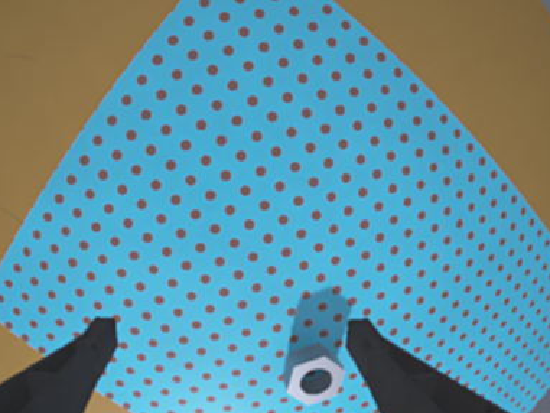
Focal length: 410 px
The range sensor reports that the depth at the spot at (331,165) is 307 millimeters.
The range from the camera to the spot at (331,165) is 307 millimeters.
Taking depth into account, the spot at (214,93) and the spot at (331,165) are 102 millimeters apart.
